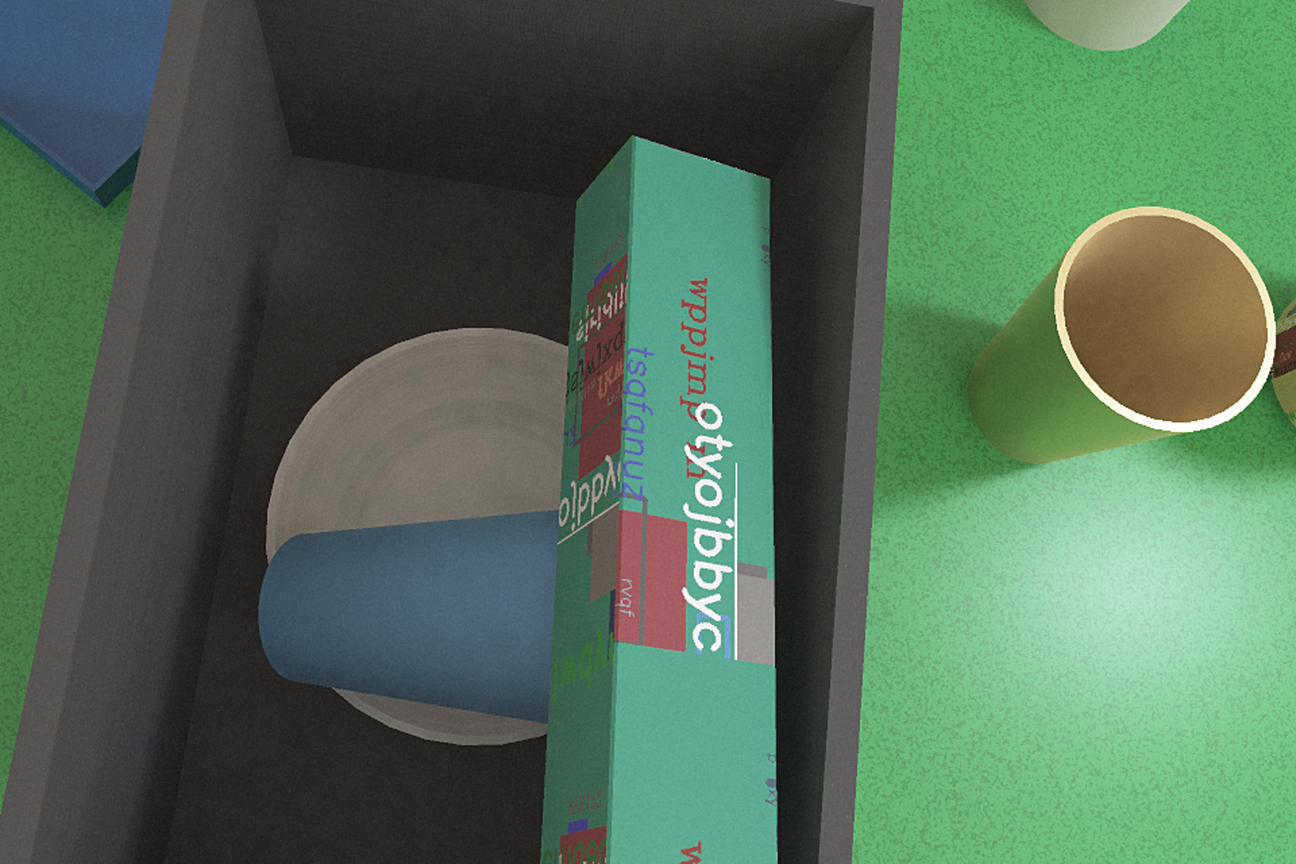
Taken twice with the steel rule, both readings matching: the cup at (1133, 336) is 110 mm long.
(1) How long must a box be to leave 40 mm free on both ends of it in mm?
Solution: 190 mm
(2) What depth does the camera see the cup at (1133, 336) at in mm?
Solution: 520 mm
